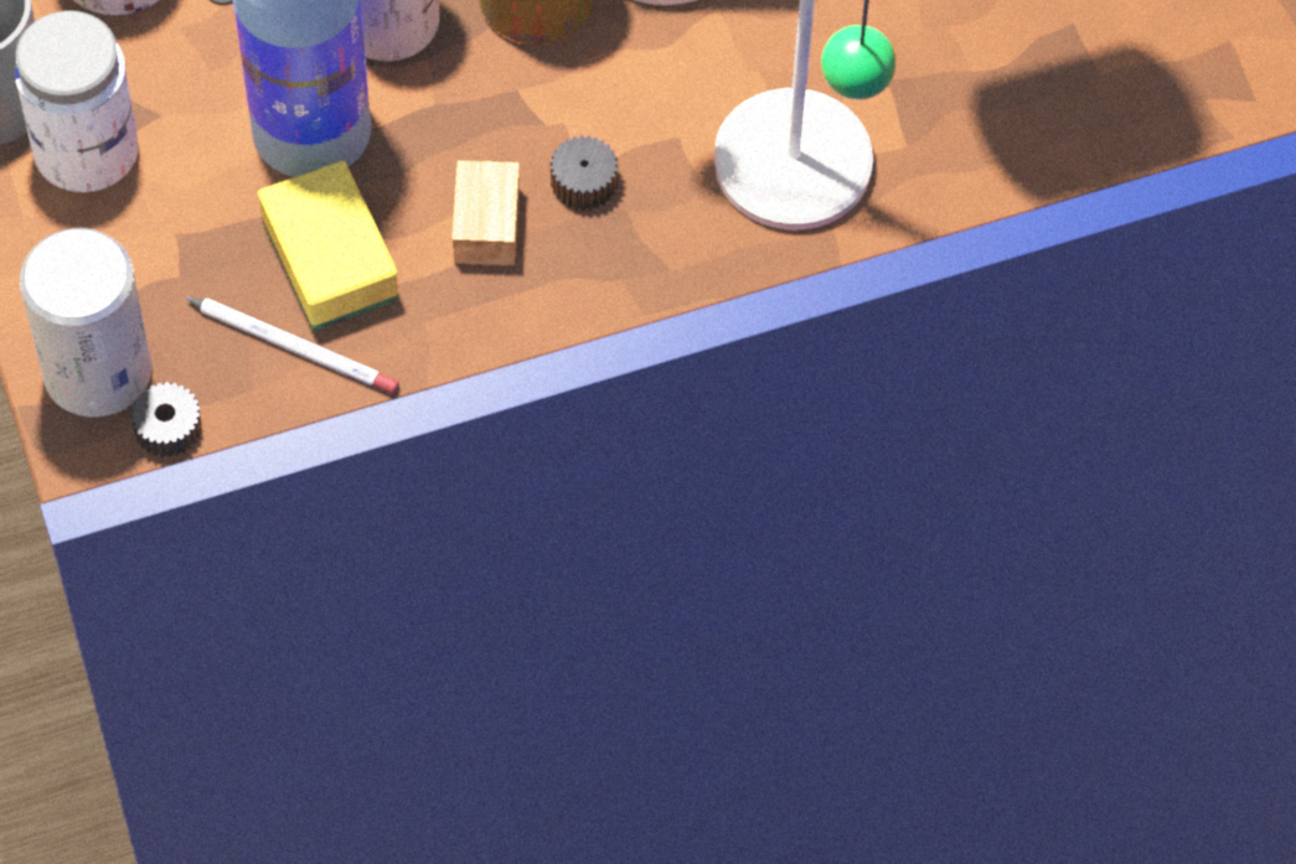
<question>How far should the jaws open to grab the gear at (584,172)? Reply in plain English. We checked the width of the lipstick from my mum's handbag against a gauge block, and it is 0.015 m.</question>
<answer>Width-wise, the gear at (584,172) comes in at 0.04 m.</answer>
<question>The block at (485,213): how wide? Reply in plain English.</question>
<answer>For the block at (485,213), the width is 0.04 m.</answer>
